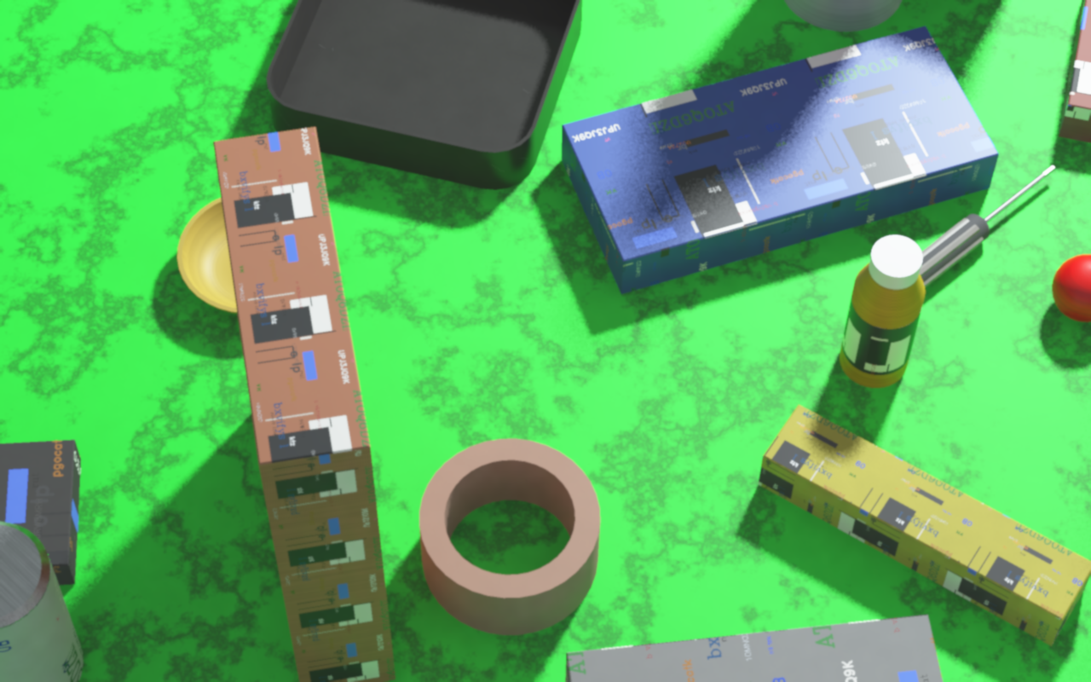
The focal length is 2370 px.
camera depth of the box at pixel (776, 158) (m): 1.53
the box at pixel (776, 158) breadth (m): 0.12
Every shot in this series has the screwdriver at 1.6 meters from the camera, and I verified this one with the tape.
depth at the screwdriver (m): 1.6
